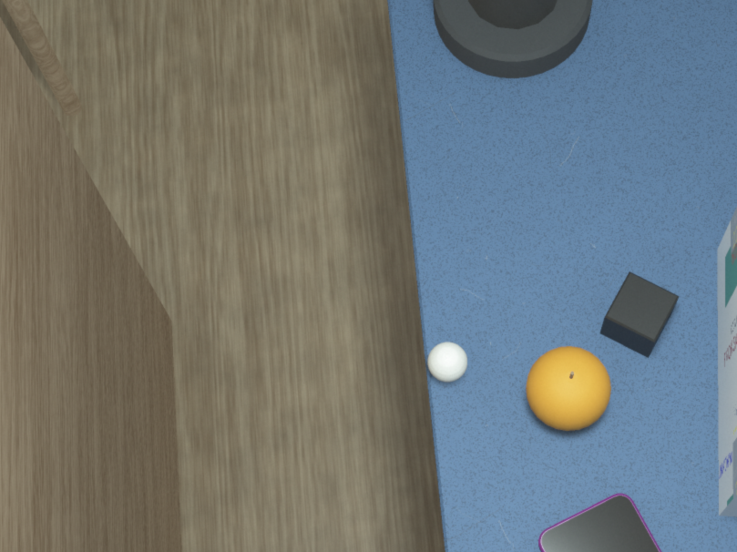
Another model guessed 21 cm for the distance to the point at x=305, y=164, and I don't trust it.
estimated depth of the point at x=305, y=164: 208.6 cm.
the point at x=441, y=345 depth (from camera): 106 cm.
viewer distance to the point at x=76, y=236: 147 cm.
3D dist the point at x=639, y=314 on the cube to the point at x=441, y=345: 14.3 cm.
